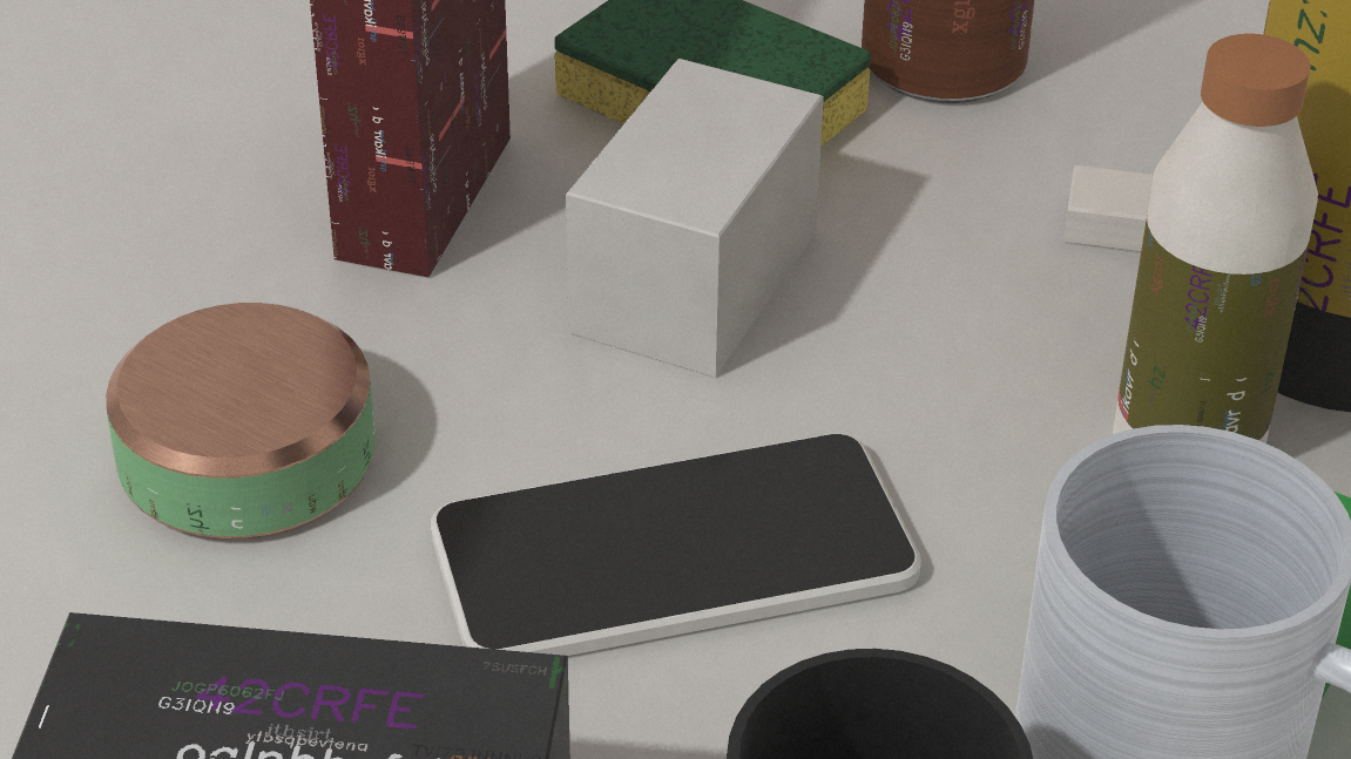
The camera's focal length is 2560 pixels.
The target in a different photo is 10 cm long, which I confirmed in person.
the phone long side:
15 cm
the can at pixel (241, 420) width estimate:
8 cm
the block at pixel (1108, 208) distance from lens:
92 cm
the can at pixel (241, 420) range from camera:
81 cm
